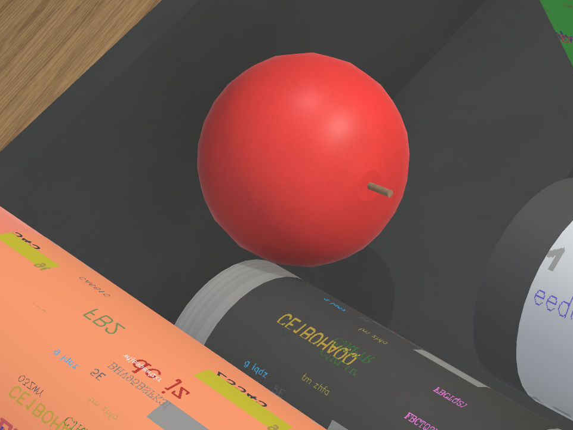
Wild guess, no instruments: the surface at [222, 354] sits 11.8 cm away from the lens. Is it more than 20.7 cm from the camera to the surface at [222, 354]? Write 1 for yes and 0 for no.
1

